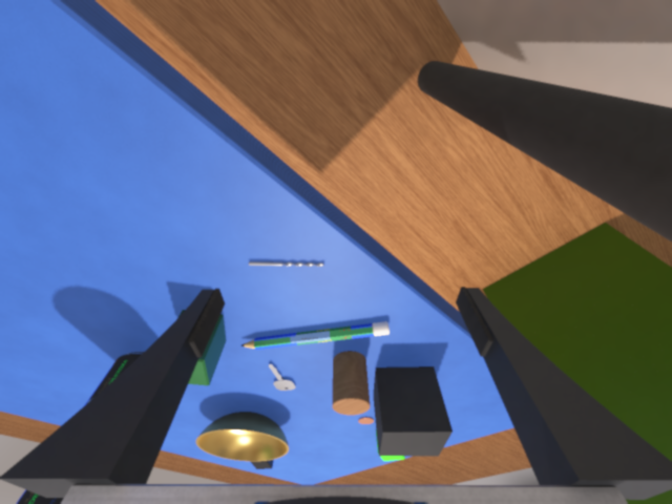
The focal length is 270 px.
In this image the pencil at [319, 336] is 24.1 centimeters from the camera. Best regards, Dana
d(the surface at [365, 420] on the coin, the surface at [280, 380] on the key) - 15 centimeters
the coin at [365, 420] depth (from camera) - 36.8 centimeters
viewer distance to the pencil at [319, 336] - 24.1 centimeters
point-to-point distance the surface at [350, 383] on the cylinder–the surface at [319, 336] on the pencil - 5.1 centimeters
